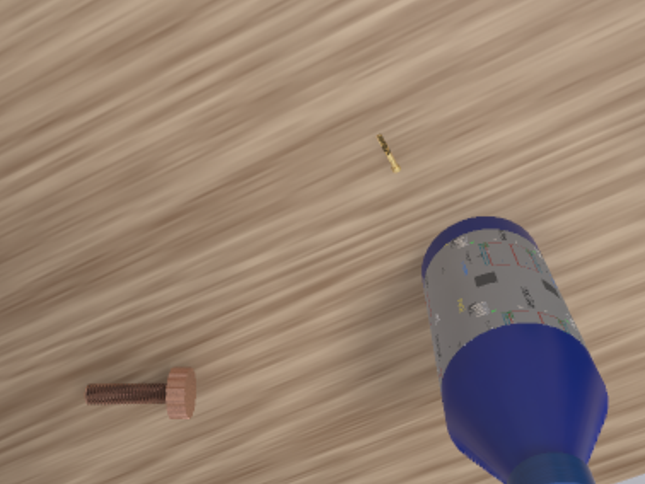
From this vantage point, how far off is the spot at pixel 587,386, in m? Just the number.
0.258
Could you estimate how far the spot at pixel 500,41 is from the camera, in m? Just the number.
0.318
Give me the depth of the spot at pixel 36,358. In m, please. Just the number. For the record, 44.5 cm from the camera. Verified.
0.445
